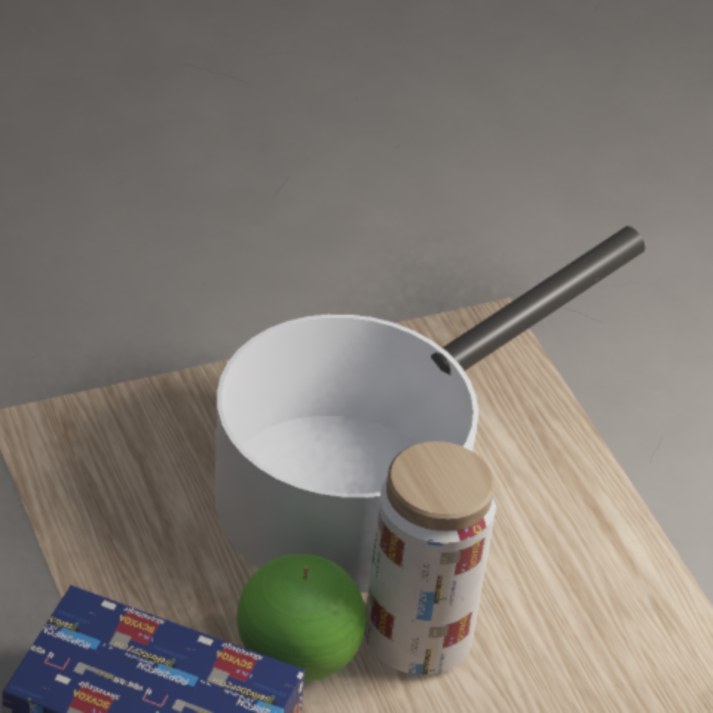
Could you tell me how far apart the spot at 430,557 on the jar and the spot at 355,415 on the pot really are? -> 0.26 meters.
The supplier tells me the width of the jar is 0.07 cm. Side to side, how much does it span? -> That 0.07 cm doesn't fit this picture. I'd estimate 0.07 meters.
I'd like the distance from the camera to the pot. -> 1.75 meters.
